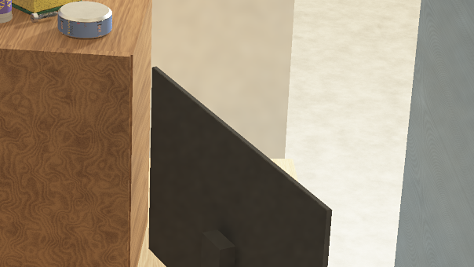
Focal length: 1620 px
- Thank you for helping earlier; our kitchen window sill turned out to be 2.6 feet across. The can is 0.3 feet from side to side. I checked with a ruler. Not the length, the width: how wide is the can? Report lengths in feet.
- 0.3 feet
